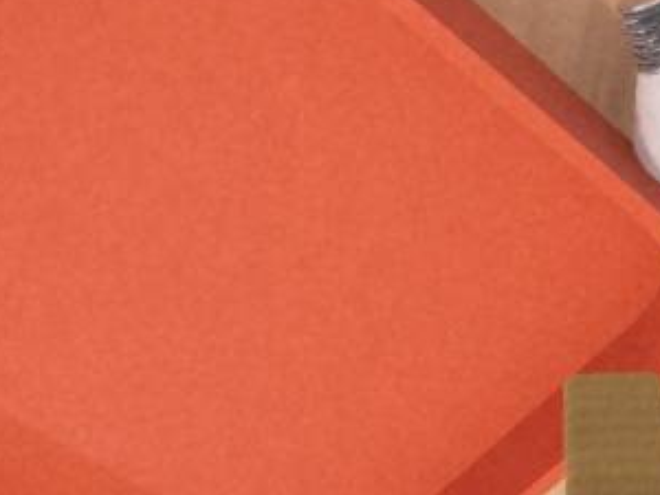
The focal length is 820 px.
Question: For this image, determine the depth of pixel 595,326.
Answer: roughly 199 millimeters

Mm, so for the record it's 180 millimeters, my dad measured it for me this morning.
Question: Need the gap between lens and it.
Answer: 180 millimeters

